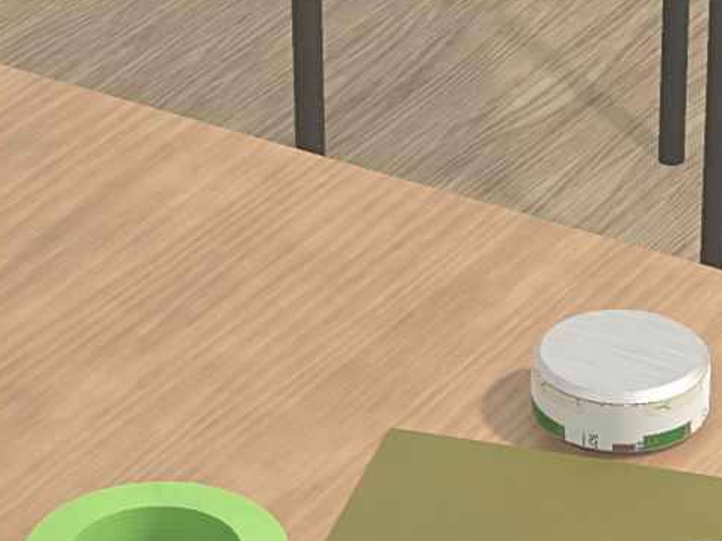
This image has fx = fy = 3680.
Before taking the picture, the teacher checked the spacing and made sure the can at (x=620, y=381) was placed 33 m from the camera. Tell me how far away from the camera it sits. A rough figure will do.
That 33 m doesn't fit this picture. I'd estimate 1.7 m.

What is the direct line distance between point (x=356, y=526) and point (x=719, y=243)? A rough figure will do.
1.8 m

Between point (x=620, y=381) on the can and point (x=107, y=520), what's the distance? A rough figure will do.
0.3 m

